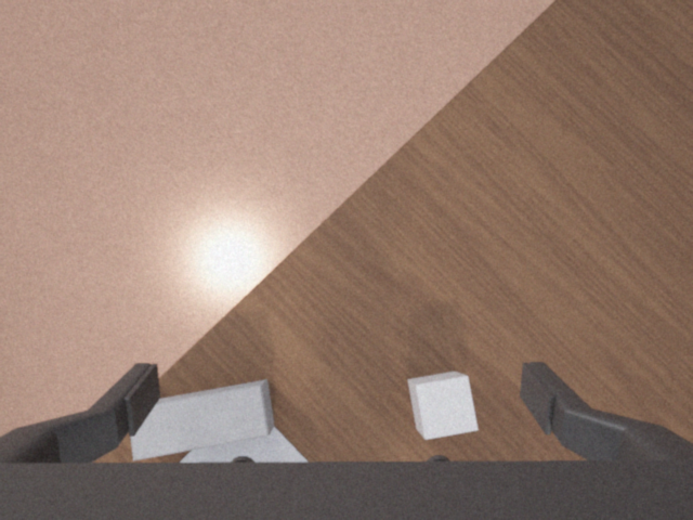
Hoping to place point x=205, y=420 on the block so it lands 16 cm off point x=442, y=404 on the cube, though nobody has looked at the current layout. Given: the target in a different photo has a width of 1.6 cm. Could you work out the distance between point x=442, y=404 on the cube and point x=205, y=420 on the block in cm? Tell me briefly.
Looks like 19.5 cm.
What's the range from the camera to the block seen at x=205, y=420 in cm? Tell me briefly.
42.1 cm from the camera.
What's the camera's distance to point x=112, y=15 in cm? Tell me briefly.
Close to 139 cm.
